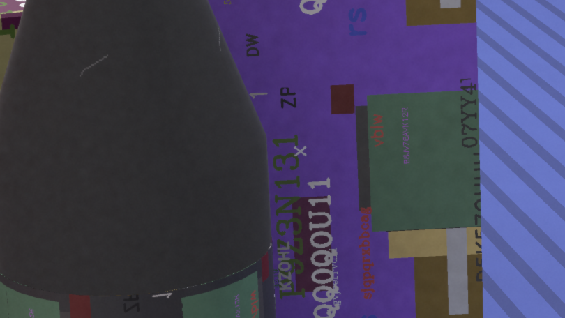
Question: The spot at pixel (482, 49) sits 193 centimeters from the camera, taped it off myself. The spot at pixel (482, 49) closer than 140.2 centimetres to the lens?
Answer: no

